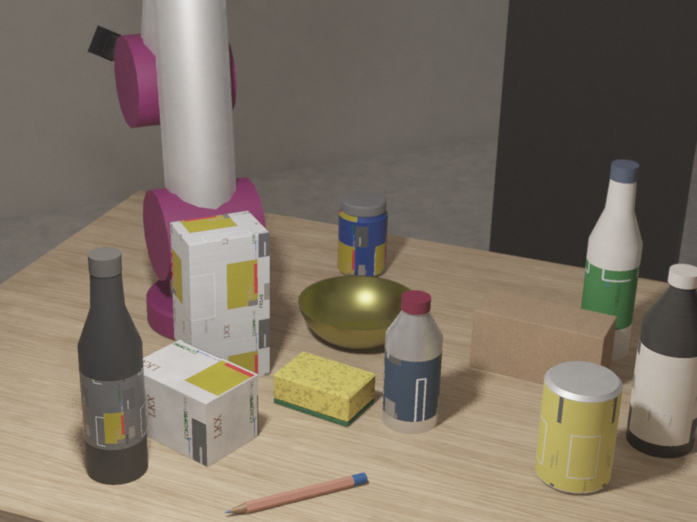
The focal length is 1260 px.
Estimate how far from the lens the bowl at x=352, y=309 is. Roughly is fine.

approx. 60 inches

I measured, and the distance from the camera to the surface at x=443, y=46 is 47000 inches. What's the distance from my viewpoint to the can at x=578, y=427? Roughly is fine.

approx. 47 inches

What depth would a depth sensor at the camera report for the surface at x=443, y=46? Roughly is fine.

That 47000 inches doesn't fit this picture. I'd estimate 178 inches.

